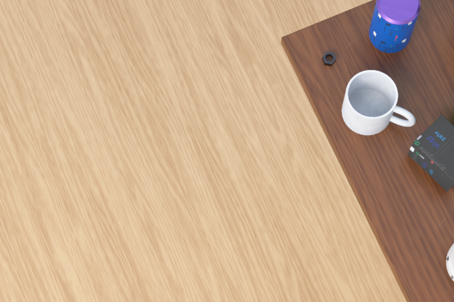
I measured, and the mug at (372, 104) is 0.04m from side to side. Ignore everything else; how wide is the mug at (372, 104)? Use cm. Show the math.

Real size ≈ 4.0 cm (as stated)
There's nothing to calculate: the width is 4.0 cm.
